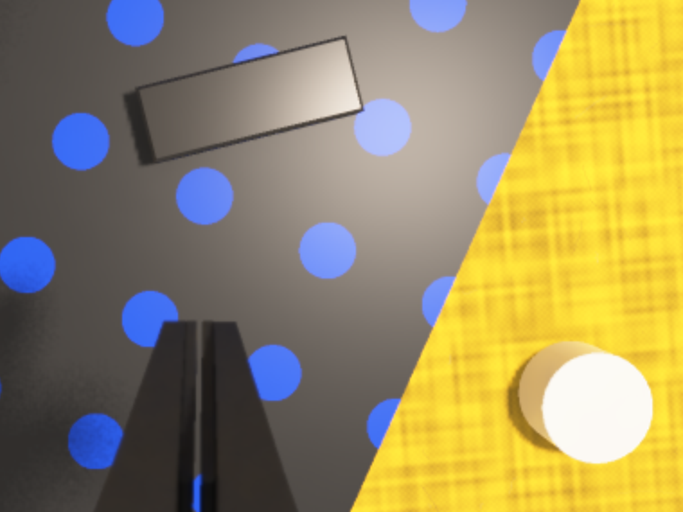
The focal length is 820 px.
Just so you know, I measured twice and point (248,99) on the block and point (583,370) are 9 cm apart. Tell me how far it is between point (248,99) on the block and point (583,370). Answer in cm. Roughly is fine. 9 cm
